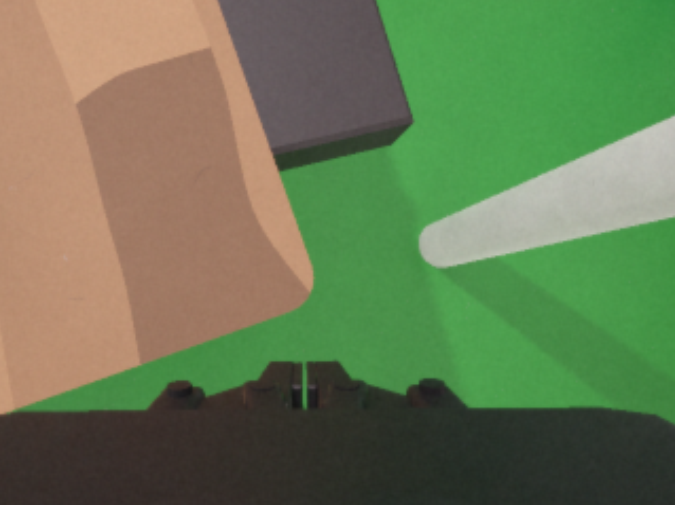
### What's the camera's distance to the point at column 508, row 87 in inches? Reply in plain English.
46.3 in, roughly.

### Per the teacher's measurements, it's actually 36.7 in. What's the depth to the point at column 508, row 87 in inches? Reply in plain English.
36.7 in.

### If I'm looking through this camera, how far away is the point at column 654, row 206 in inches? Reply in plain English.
That's 17 in.

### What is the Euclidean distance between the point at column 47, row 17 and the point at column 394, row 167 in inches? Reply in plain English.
It comes to 30.1 in.

